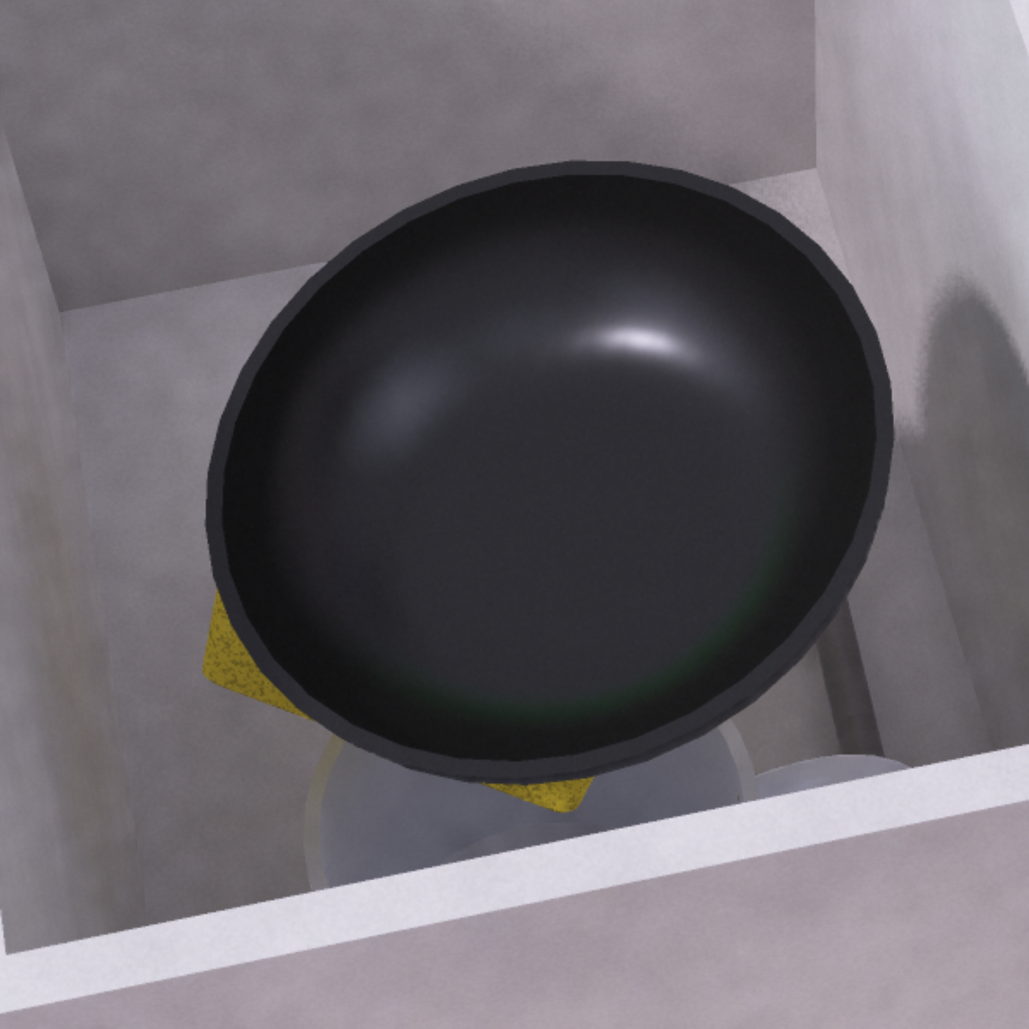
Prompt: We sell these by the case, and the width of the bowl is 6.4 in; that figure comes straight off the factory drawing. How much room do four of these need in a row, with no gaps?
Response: That would be 25.6 in.

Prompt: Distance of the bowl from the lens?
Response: 34 in from the camera.

